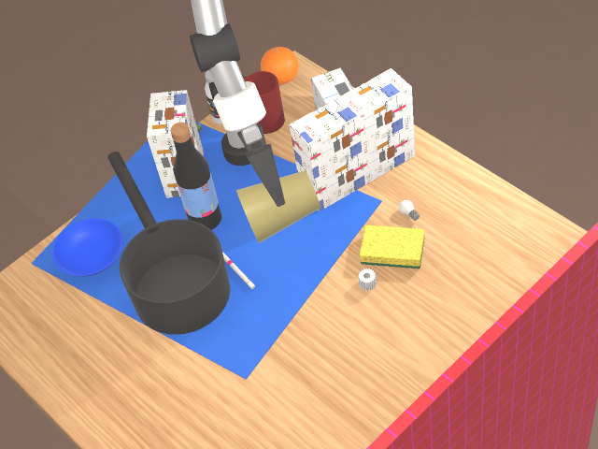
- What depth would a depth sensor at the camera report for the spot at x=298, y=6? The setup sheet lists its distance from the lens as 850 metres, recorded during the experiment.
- About 3.41 metres, going by the photo. Is 850 metres a typo?
